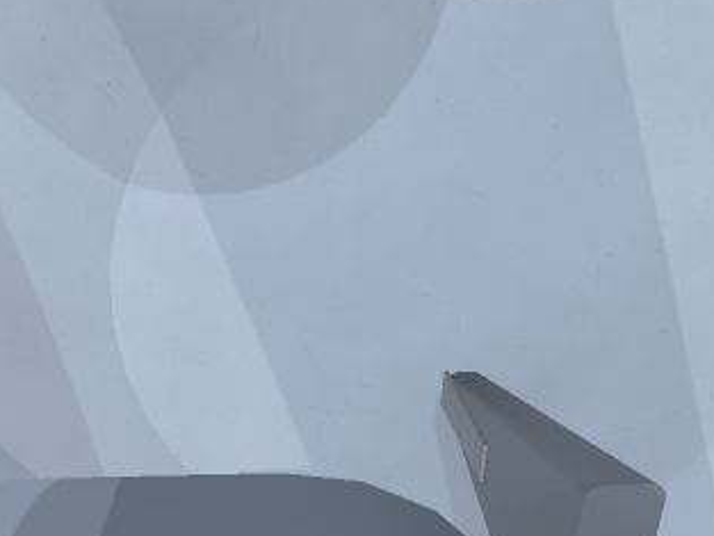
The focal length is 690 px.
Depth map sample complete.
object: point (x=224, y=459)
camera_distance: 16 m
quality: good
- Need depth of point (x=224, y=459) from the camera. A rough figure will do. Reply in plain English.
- 16 m can't be right. It looks like about 16cm.
